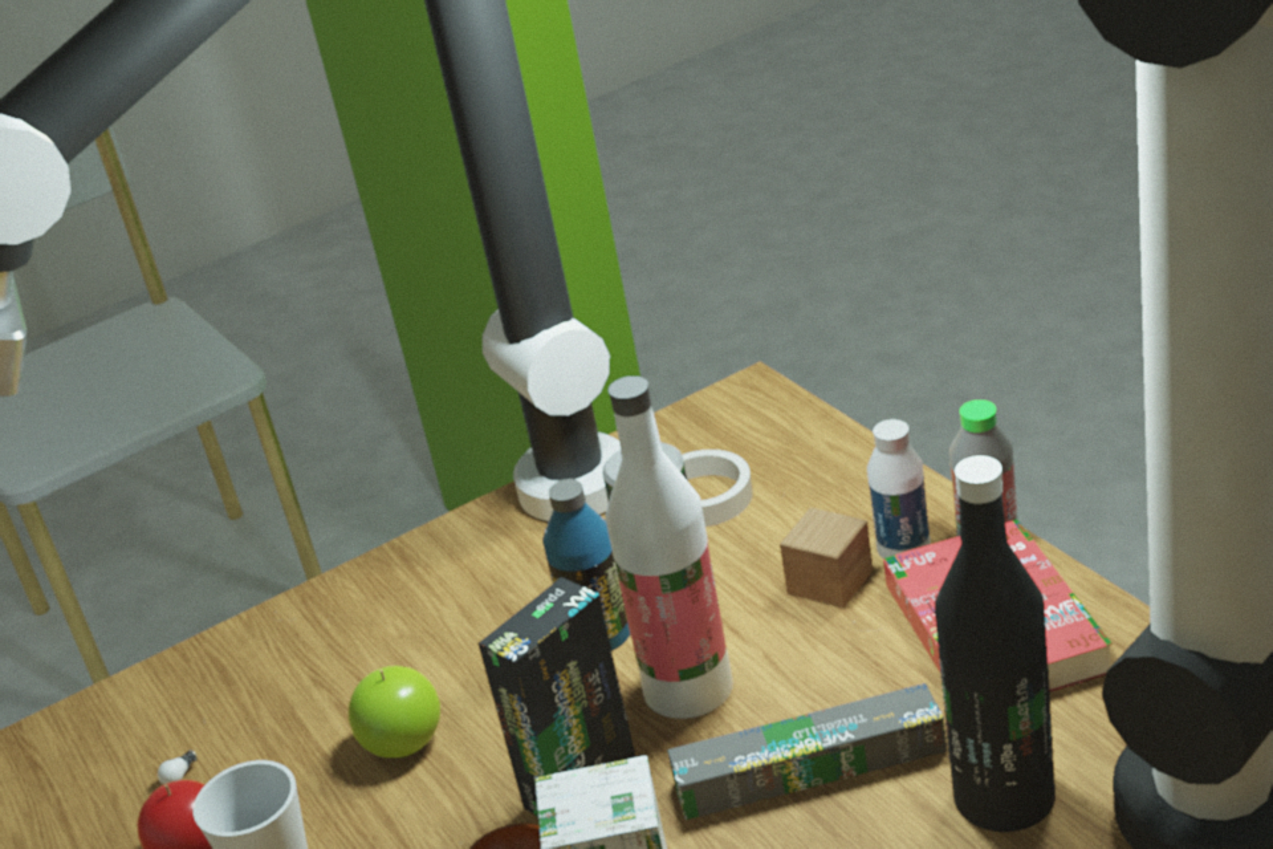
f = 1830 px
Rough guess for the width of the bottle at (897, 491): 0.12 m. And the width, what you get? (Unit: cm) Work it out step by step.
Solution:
Depth ≈ 159.2 cm
Edges: (871, 491), (925, 485)
Size in the image = √((925 − 871)² + (491 − 485)²) = 54 px
Actual size = depth × size in the image / focal length = 159.2 × 54 / 1830 = 4.7 cm
